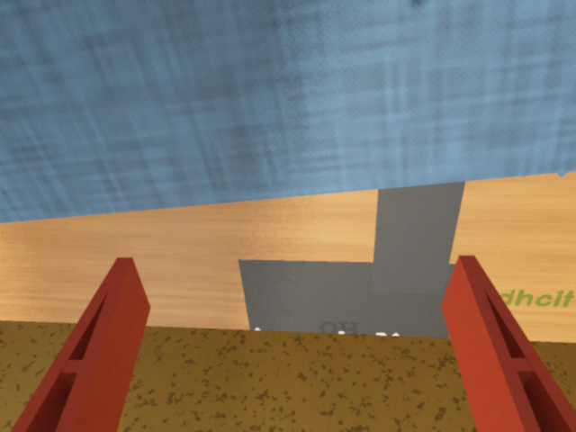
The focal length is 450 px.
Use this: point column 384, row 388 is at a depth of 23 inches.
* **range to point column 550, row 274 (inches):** 10
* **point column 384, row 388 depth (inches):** 23
